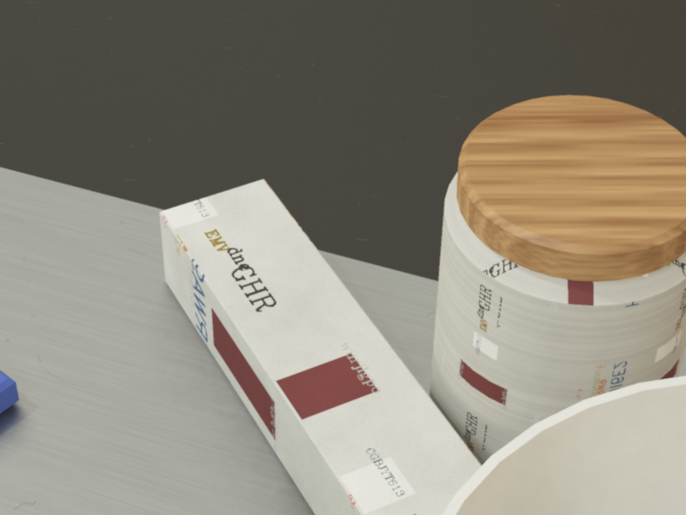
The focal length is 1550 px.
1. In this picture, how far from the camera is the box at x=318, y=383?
542 millimeters
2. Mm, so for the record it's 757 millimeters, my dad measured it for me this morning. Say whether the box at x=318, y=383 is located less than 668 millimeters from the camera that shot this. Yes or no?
no
